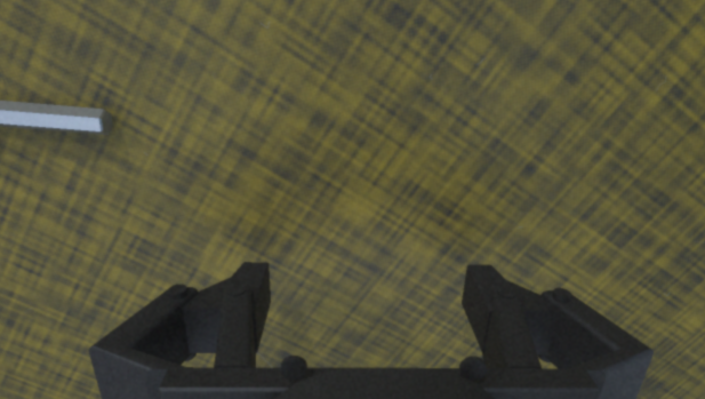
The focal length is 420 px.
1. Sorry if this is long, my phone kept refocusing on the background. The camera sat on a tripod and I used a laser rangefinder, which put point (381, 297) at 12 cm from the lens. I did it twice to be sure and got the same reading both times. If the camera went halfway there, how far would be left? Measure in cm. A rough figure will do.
That would be 6 cm.
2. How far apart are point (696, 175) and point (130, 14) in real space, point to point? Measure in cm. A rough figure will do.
It comes to 14 cm.
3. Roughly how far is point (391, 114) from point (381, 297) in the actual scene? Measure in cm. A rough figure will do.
Straight line: 5 cm.
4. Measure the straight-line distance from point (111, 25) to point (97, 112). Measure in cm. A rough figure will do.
Straight line: 2 cm.
